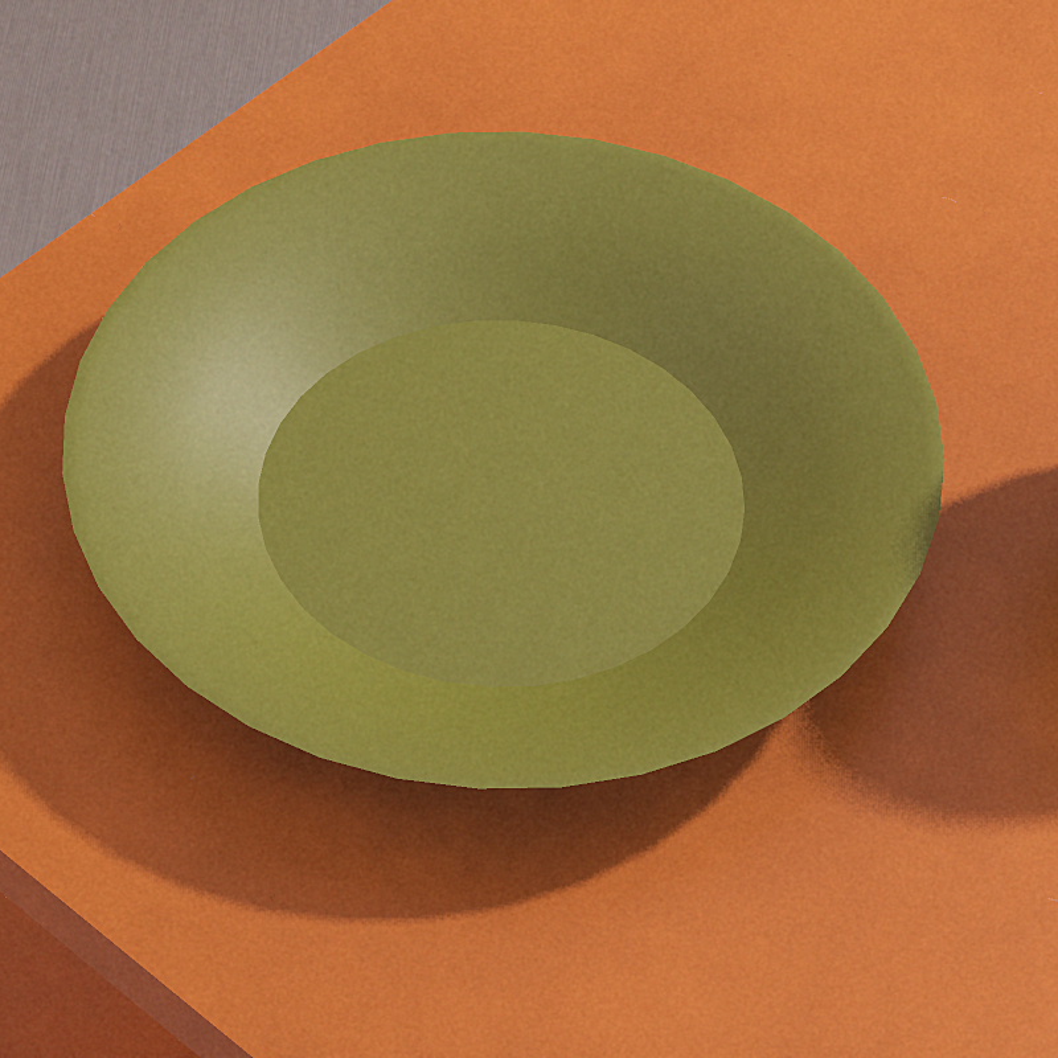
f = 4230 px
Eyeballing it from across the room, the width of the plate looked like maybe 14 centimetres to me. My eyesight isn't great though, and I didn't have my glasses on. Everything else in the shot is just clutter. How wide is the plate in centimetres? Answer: Somewhere near 15.6cm.
